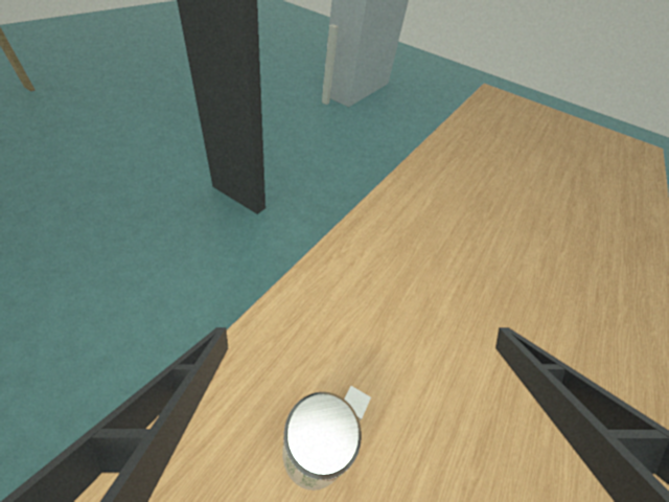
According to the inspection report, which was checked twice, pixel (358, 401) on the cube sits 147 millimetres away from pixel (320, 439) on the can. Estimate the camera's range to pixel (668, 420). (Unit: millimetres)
Depth: 606 mm.
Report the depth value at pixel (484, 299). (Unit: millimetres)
The camera is 735 mm from pixel (484, 299).
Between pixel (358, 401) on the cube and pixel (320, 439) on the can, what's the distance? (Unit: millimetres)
It comes to 147 mm.
